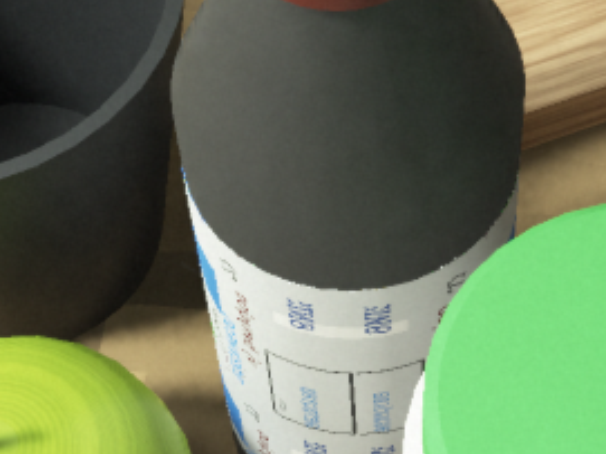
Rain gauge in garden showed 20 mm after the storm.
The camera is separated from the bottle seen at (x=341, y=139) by 284 mm.
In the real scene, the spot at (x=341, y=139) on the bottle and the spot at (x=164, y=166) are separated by 117 mm, point to point.
